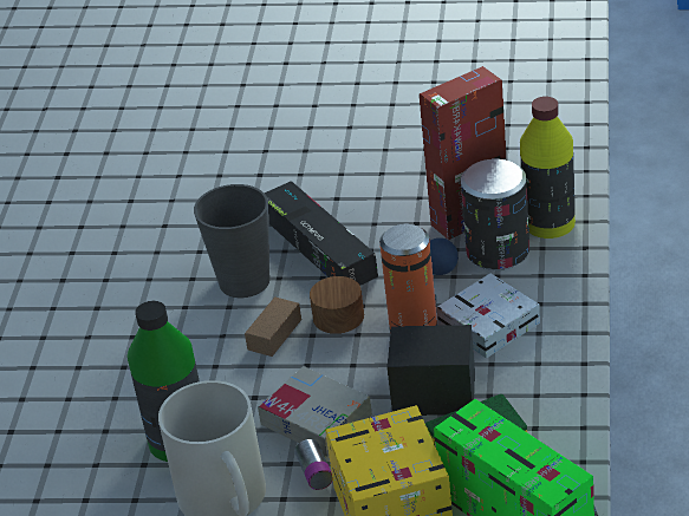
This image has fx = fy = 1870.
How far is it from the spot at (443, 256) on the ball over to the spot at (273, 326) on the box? Estimated: 21 centimeters.
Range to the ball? The depth is 212 centimeters.
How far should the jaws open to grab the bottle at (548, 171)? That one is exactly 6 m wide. I think there's been a mix-up: it looks like 6 centimeters, not 6 m.
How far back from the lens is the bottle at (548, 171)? About 213 centimeters from the camera.
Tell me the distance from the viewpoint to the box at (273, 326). About 205 centimeters.
